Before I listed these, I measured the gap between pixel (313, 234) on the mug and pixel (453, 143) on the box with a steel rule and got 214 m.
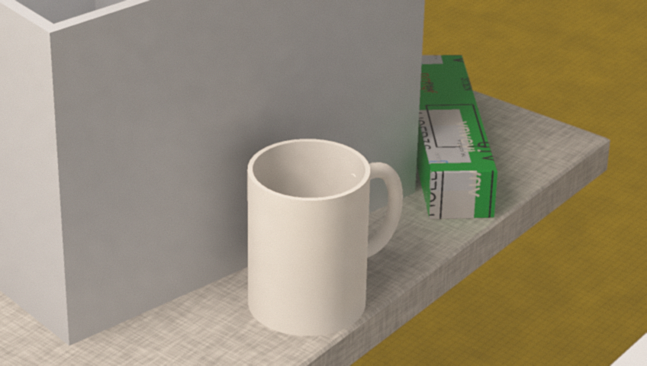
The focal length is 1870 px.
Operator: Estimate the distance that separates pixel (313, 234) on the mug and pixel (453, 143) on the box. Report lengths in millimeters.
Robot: 214 m can't be right. It looks like about 214 mm.
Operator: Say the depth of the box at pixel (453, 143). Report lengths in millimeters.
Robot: 1339 mm
